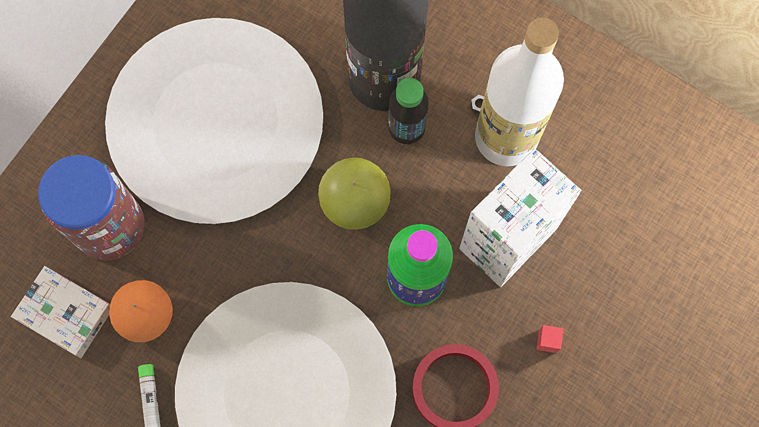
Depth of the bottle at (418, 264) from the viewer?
115.3 cm.
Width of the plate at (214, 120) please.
25.8 cm.
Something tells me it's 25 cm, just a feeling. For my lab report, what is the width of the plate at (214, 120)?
25.8 cm.
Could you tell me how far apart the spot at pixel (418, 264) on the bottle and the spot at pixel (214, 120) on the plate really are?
34.3 cm.
